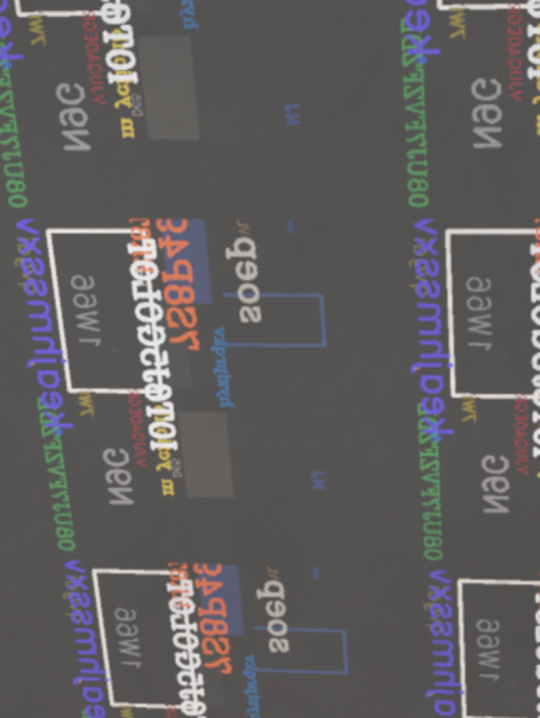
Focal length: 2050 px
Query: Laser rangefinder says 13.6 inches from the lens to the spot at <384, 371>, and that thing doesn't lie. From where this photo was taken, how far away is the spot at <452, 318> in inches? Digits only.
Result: 13.3
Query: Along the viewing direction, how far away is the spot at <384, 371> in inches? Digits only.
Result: 13.6
